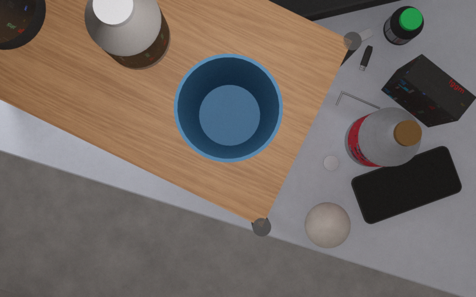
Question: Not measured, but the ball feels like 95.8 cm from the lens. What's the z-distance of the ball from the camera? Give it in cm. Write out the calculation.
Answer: Physical size ≈ 6.5 cm
Edge pixels: (304, 225), (350, 225)
Size in the image = 350 - 304 = 46 px
Focal length ≈ 880 px
Distance = focal length · physical size / size in the image = 880 · 6.5 / 46 = 124.3 cm
